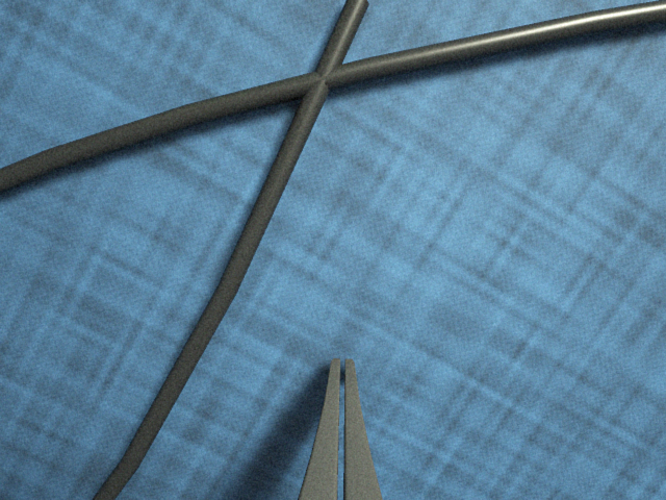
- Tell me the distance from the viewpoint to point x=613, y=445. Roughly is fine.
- 10cm
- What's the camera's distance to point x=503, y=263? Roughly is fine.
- 9cm
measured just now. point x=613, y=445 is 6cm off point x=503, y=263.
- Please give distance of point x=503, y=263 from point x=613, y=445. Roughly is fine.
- 6cm
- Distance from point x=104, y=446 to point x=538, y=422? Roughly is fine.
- 11cm
